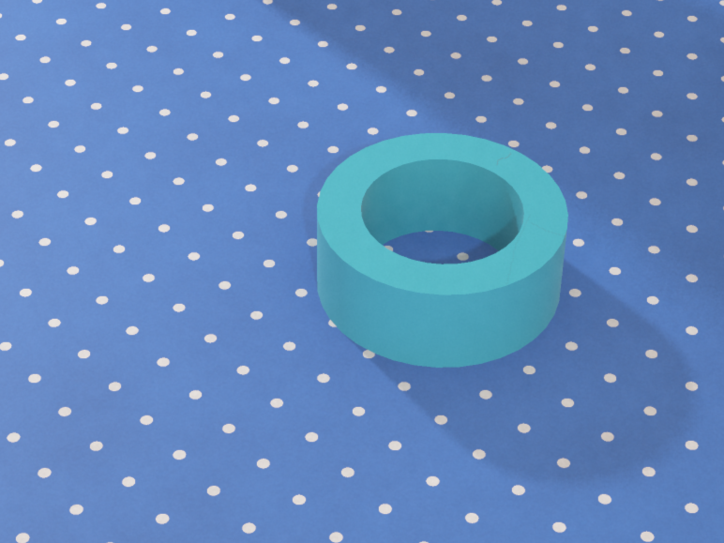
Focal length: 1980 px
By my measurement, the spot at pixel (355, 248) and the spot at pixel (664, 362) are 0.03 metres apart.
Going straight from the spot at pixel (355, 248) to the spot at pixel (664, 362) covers 0.03 metres.
